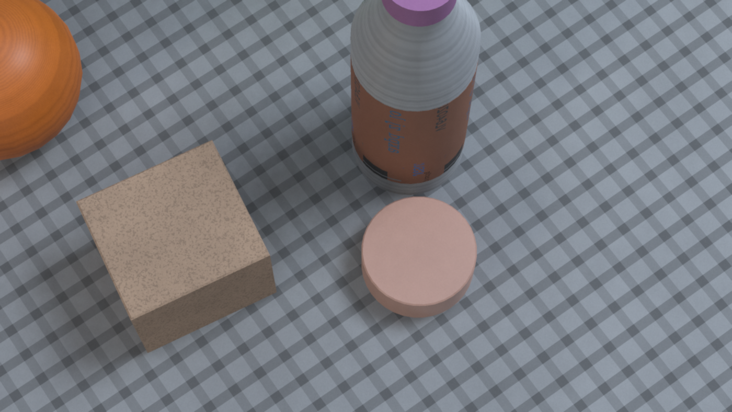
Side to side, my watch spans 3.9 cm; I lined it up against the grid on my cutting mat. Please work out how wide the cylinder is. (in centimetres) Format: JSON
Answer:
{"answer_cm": 5.2}
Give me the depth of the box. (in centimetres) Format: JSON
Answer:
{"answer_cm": 66}
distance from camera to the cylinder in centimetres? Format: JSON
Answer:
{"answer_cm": 69.7}
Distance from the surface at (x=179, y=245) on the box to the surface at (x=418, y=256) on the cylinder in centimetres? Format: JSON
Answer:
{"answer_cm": 11.1}
